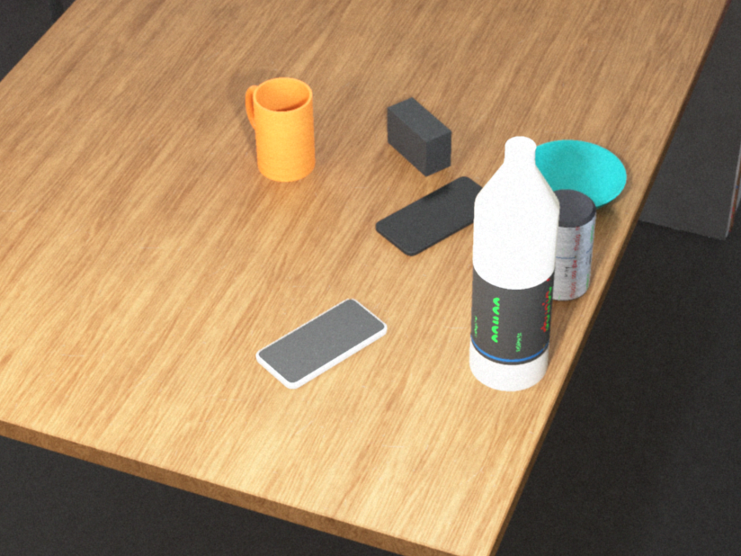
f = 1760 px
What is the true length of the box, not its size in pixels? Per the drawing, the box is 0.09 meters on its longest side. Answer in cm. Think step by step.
Physical size ≈ 9.0 cm (from the question)
So the length is 9.0 cm.
